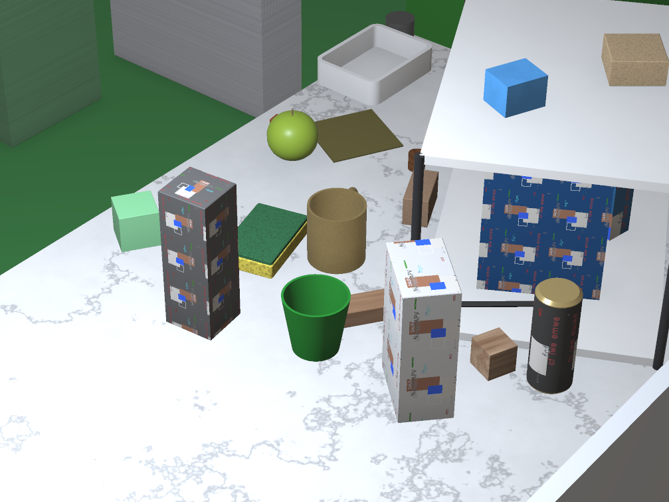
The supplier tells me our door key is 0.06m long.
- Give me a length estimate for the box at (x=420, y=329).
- 0.21m
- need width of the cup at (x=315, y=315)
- 0.07m
